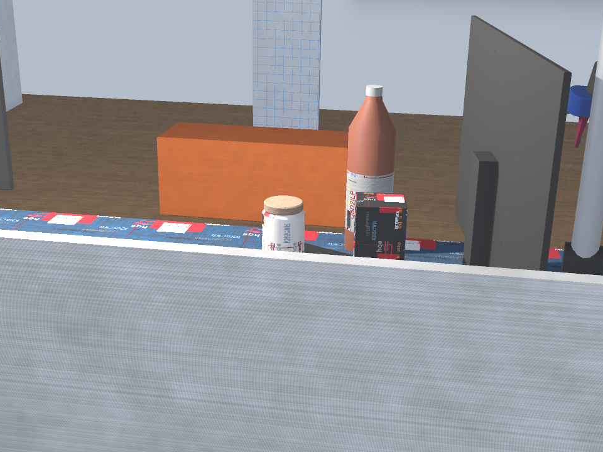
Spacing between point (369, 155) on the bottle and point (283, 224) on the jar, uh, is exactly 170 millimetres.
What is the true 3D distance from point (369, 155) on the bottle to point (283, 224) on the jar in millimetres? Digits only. 170
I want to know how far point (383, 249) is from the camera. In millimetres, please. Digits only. 948
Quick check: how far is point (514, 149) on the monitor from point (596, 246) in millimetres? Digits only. 236
